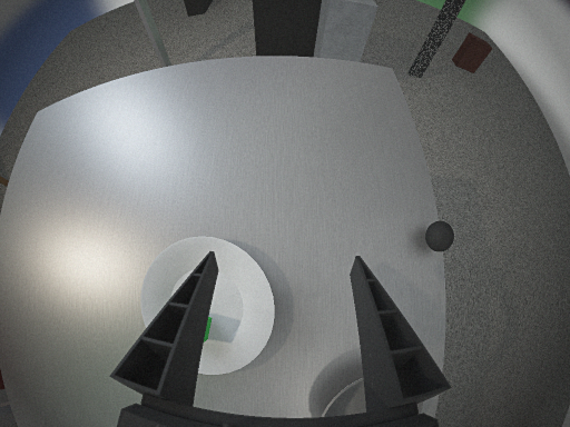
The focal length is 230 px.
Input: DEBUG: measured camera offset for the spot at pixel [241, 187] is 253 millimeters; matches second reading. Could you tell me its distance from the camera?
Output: 253 millimeters
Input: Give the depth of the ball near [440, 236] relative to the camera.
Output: 210 millimeters
